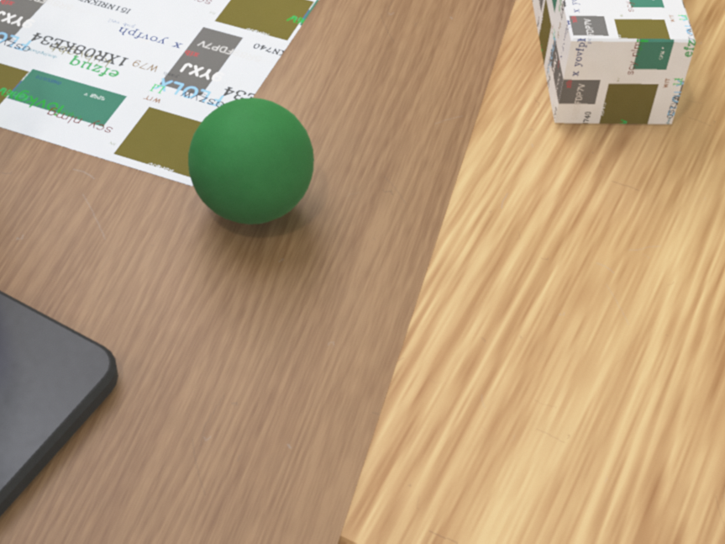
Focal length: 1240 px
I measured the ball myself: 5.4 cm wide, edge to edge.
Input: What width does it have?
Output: 5.4 cm.
